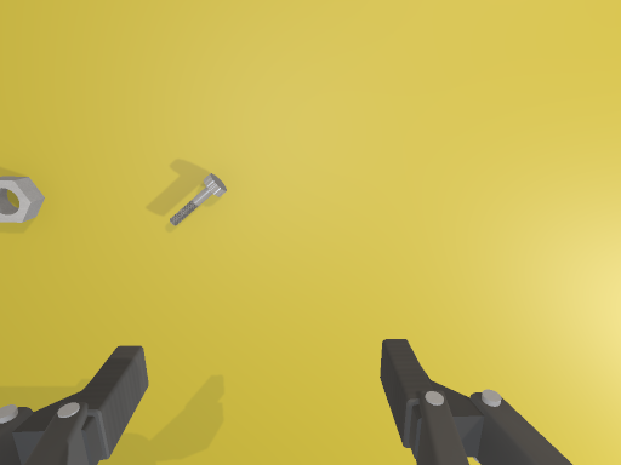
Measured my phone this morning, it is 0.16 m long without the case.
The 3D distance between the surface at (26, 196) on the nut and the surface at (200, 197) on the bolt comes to 0.102 m.
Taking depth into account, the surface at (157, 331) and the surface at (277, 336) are 0.087 m apart.
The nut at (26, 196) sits 0.219 m from the camera.
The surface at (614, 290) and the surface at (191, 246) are 0.309 m apart.
